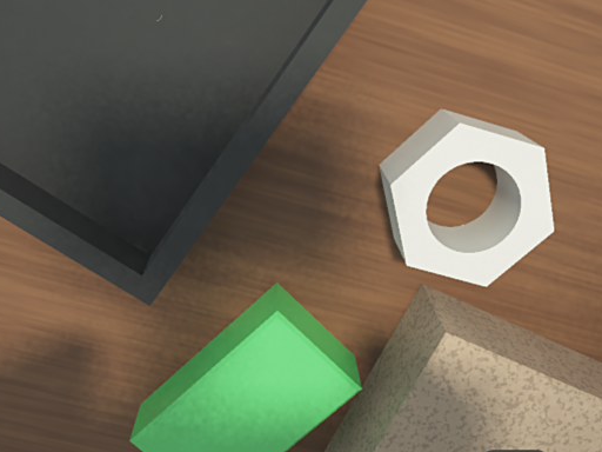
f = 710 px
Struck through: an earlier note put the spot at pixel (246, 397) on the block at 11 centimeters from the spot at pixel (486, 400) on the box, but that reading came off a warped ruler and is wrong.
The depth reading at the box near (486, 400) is 18.5 centimeters.
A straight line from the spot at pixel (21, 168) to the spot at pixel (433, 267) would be 11.2 centimeters long.
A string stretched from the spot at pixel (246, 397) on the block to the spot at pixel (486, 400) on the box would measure 6.4 centimeters.
